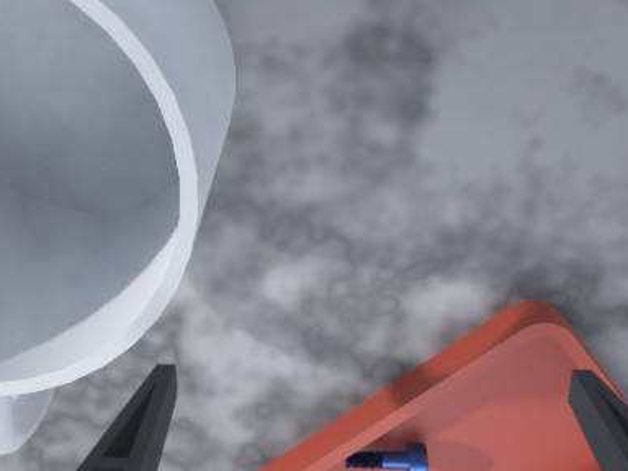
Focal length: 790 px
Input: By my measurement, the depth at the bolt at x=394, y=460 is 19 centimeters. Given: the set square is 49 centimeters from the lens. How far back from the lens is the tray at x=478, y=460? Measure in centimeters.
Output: 19.8 centimeters
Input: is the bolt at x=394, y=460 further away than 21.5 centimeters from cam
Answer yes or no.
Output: no
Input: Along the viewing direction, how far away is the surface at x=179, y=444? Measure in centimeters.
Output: 19.7 centimeters
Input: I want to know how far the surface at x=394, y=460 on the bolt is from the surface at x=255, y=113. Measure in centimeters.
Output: 8.8 centimeters
